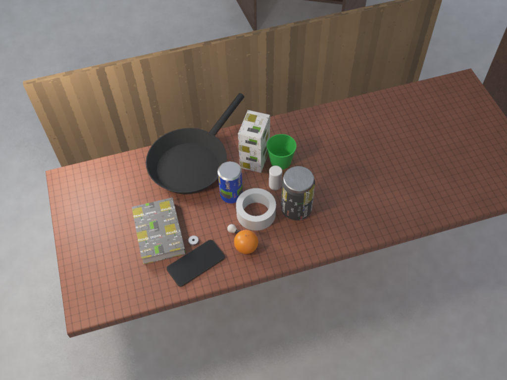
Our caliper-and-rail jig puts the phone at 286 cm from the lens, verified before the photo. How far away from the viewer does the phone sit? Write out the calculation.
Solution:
Distance = 286.0 cm (as stated)
So the depth is 286.0 cm.
